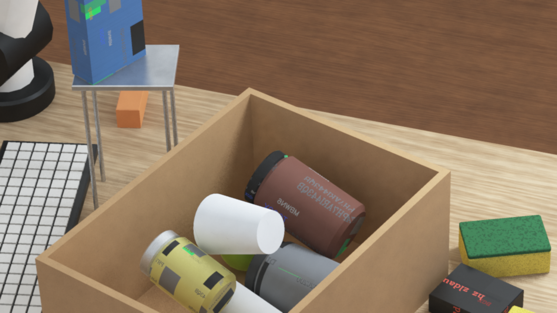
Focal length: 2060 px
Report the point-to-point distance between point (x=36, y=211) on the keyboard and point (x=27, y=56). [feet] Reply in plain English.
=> Straight line: 0.8 feet.
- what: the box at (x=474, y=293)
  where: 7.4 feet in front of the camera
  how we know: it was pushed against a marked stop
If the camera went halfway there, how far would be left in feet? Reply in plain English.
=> Going by the figure you gave, it's 3.7 feet.
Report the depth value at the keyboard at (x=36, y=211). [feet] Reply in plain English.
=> It's 7.9 feet away.
